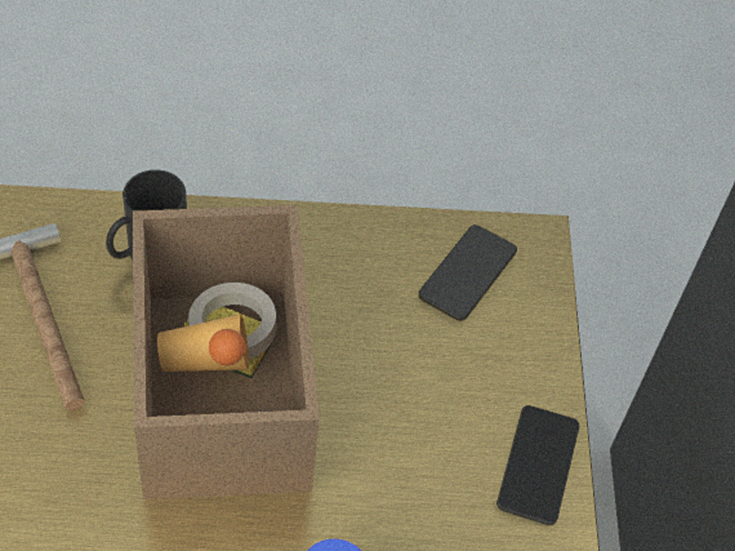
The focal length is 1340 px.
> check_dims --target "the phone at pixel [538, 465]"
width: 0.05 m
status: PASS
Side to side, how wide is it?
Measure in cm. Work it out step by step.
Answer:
Actual size = 5.0 cm, as given
So the width is 5.0 cm.
